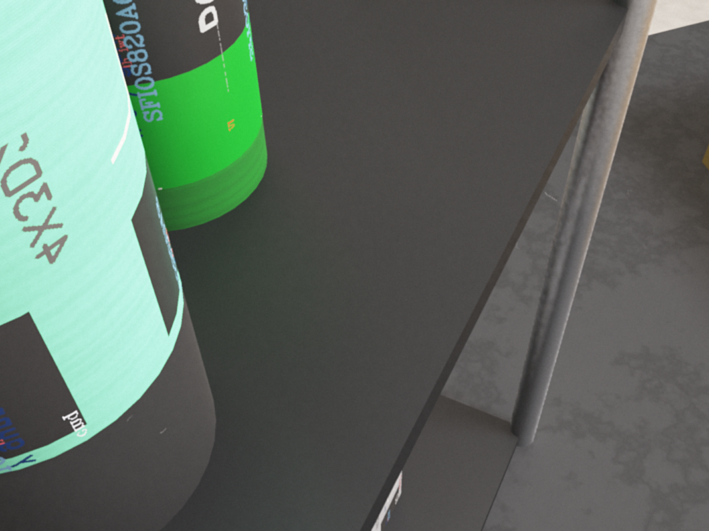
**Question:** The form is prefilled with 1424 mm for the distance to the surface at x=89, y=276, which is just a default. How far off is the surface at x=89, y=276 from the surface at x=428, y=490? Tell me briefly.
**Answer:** About 411 mm apart.

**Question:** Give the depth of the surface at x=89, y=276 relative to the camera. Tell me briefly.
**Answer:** Approximately 109 mm.

